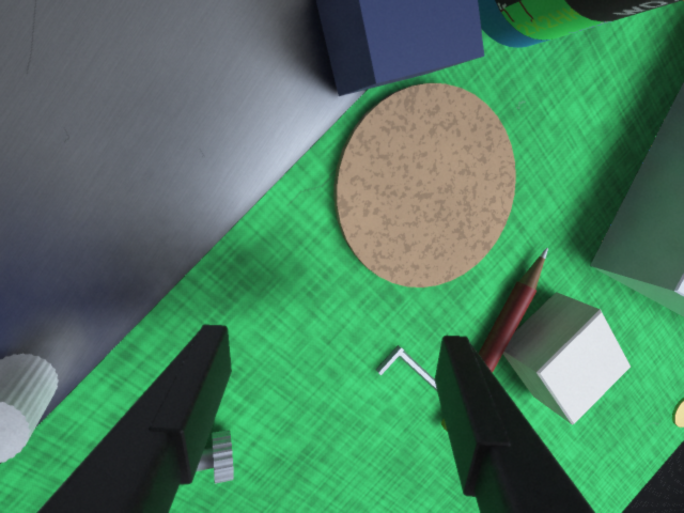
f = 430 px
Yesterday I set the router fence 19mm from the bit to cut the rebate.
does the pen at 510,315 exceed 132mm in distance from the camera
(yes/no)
yes
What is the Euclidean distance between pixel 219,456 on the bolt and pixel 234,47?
154mm
